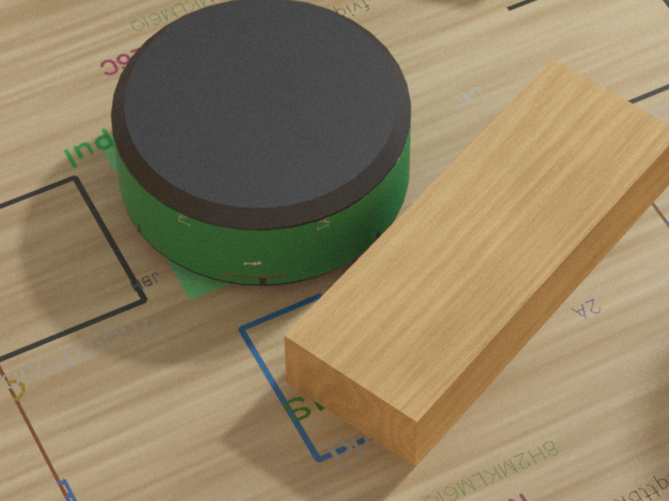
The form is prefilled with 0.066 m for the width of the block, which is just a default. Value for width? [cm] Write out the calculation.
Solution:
Distance from the camera ≈ 68.0 cm
Opposite edges: (417, 198), (549, 316)
Size in pixels = sqrt((549 - 417)^2 + (316 - 198)^2) = 177 px
Focal length ≈ 2430 px
Real size = distance from the camera * size in pixels / focal length = 68.0 * 177 / 2430 = 5.0 cm
